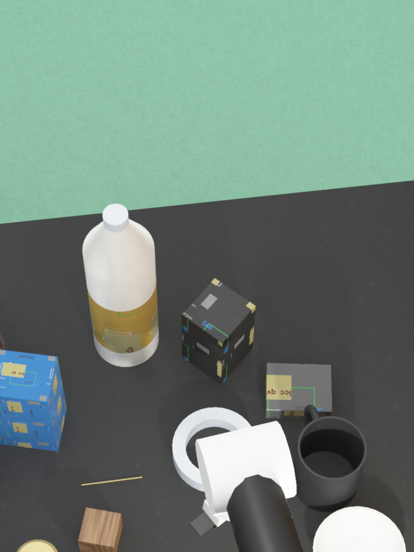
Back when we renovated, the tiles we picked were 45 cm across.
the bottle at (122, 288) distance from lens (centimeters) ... 171
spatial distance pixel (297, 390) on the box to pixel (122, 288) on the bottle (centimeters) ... 30
